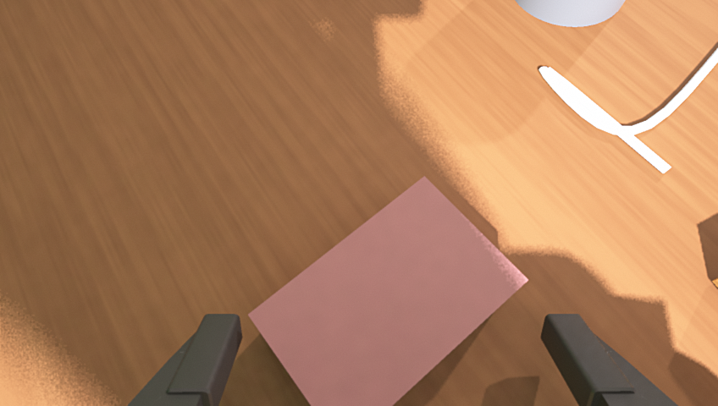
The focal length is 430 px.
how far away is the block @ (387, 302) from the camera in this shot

Maybe 4.4 inches.

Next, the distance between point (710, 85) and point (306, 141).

The distance is about 6.1 inches.

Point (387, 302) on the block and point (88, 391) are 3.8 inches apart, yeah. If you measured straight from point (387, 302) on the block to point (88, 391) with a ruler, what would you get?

The answer is 3.8 inches.

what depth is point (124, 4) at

That's 7.6 inches.

